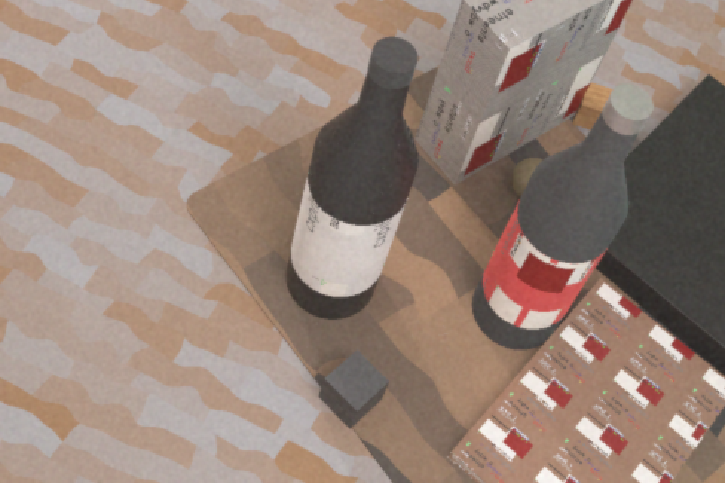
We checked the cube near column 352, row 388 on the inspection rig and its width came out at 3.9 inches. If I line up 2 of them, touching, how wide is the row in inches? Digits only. 7.8
